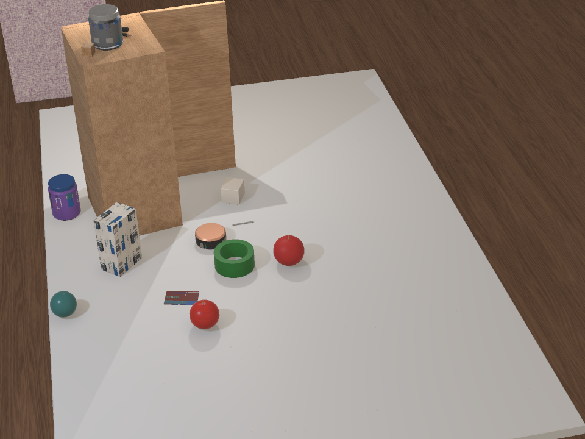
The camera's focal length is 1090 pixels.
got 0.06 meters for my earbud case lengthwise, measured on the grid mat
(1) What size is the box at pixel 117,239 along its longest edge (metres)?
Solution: 0.18
